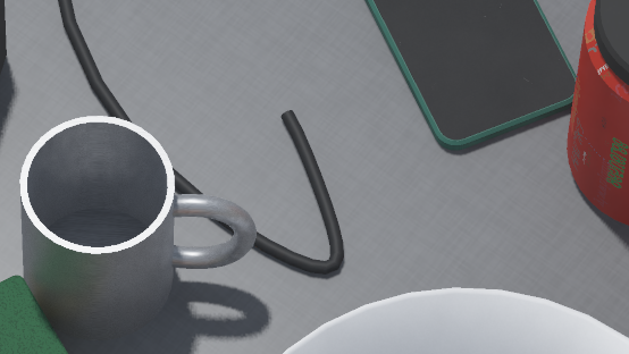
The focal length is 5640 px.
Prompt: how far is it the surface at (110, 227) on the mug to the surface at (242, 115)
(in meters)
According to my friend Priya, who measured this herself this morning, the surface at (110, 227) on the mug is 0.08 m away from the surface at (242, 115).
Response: Straight line: 0.08 m.

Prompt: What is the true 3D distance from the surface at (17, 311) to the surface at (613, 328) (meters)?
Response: Straight line: 0.25 m.

